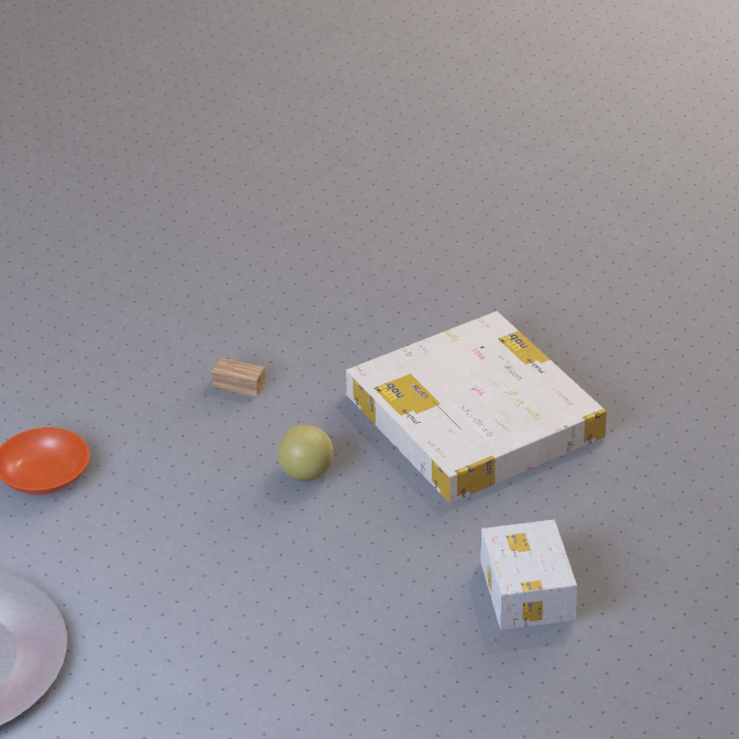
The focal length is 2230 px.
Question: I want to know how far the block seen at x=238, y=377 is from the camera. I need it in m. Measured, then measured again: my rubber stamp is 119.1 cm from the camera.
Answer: 2.41

